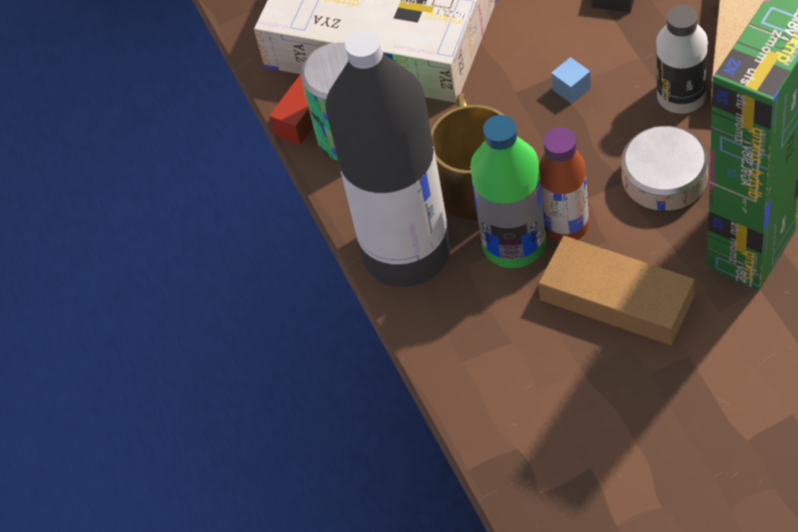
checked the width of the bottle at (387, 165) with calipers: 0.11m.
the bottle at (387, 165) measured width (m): 0.11
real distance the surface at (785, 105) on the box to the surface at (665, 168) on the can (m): 0.33
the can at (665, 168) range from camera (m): 2.3
